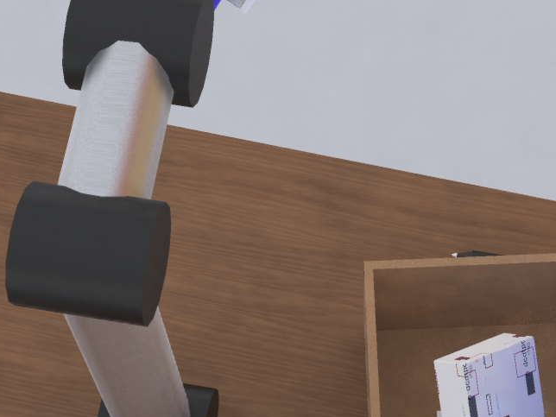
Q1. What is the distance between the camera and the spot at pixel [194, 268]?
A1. It's roughly 2.08 m from the lens.

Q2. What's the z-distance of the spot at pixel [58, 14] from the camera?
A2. It's 3.05 m away.

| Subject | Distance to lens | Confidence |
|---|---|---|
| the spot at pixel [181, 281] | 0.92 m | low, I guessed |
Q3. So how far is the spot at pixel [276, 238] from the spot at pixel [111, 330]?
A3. I get 0.58 m.

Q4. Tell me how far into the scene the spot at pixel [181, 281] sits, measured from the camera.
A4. Estimated at 2.07 m.

